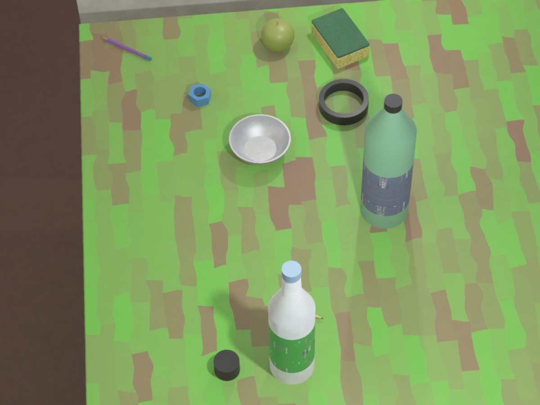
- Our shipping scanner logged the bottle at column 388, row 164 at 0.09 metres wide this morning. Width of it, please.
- 0.09 metres
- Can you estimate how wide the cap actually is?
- 0.04 metres wide.
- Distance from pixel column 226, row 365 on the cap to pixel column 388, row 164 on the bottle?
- 0.45 metres
